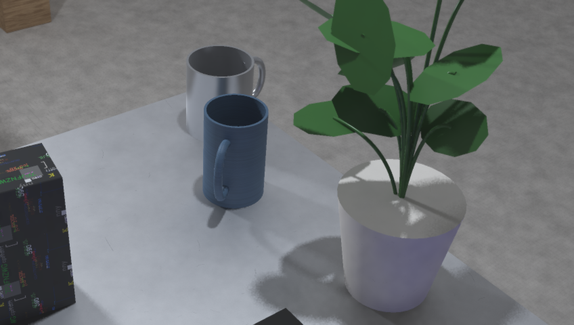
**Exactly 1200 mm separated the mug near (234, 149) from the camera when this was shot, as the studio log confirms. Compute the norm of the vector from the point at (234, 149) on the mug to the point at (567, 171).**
approximately 2410 mm

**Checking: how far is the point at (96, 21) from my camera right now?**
approximately 4086 mm

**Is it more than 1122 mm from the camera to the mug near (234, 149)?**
yes

